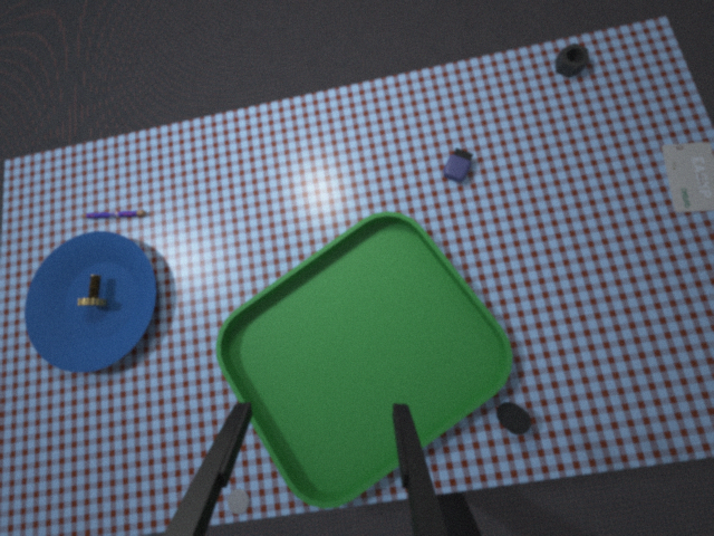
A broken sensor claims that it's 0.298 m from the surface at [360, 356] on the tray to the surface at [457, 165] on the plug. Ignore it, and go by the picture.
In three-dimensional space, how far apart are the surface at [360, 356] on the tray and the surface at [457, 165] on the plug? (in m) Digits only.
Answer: 0.262
